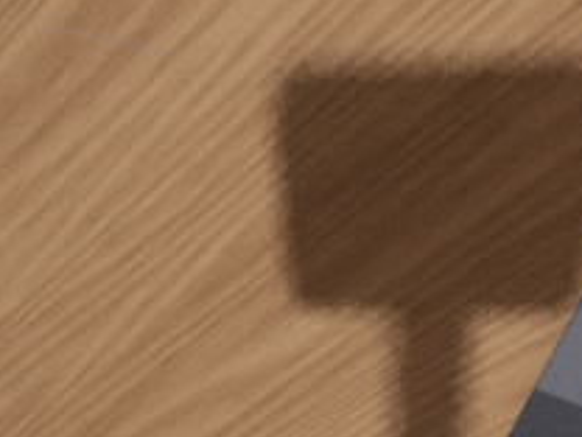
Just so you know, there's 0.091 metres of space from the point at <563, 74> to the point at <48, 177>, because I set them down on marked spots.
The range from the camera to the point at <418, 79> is 0.141 metres.
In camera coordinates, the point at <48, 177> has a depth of 0.167 metres.
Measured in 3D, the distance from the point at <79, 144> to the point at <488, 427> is 0.09 metres.
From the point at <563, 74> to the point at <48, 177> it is 0.091 metres.
